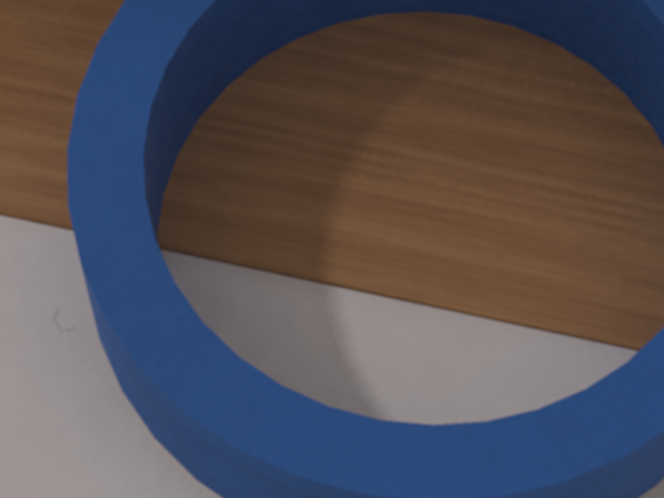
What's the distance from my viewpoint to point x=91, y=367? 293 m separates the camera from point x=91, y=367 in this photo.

I think there's been a mix-up: it looks like 293 mm, not 293 m.

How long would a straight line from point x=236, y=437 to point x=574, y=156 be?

About 75 mm

